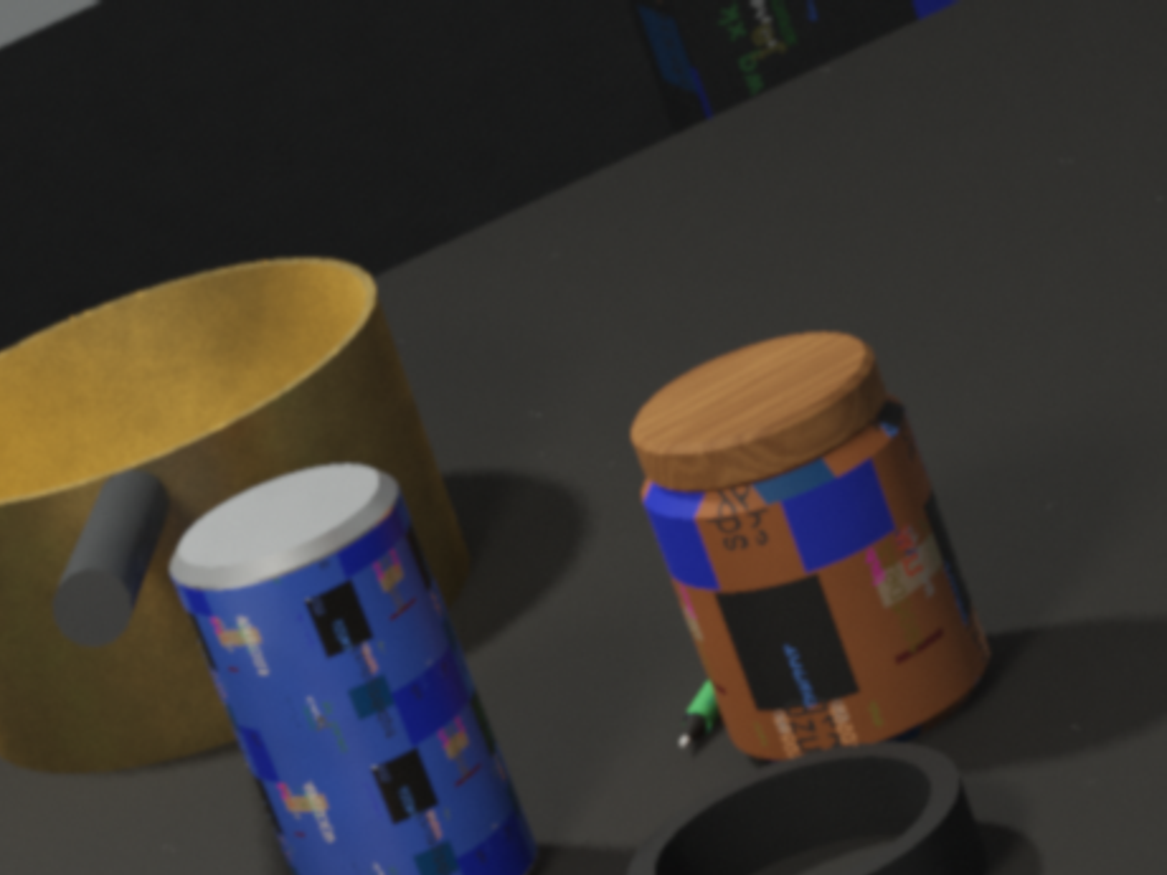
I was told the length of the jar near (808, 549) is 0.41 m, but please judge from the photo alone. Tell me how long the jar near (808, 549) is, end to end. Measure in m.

approx. 0.12 m

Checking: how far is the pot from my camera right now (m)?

approx. 1.92 m

